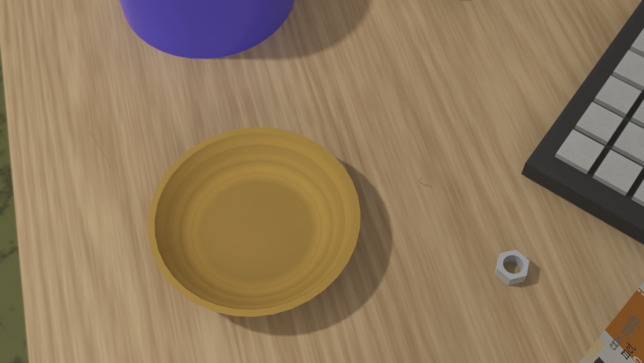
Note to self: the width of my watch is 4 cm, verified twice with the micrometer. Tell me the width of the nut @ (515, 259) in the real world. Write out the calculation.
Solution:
Distance from the camera ≈ 36.0 cm
Opposite edges: (497, 264), (527, 270)
Size in pixels = √((527 − 497)² + (270 − 264)²) = 31 px
Focal length ≈ 830 px
Actual size = distance from the camera × size in pixels / focal length = 36.0 × 31 / 830 = 1.3 cm
